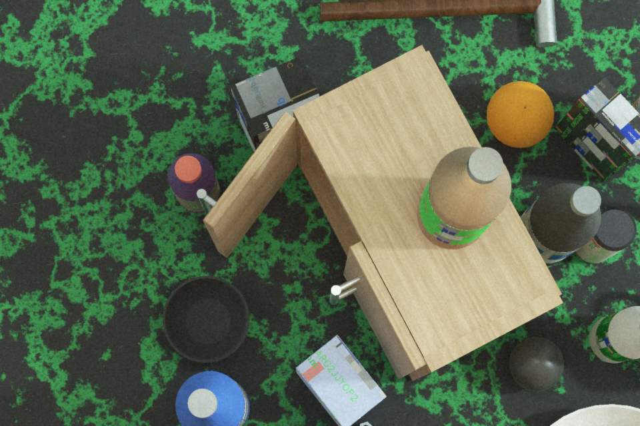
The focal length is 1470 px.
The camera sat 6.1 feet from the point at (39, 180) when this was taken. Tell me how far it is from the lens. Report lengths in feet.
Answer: 6.1 feet
